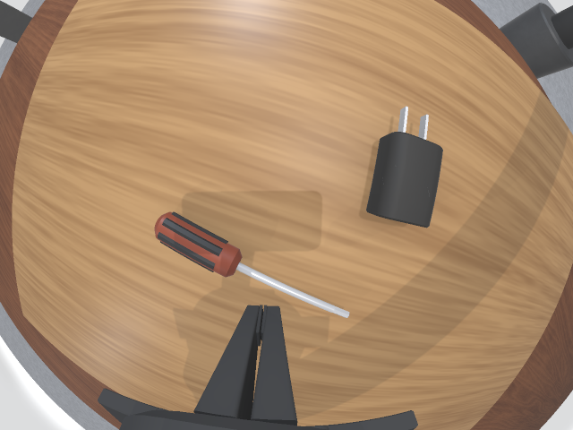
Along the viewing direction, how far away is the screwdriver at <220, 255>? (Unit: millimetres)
The screwdriver at <220, 255> has a depth from the camera of 110 mm.
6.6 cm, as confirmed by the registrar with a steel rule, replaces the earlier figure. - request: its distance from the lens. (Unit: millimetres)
The camera sees the screwdriver at <220, 255> at a depth of 66 mm.
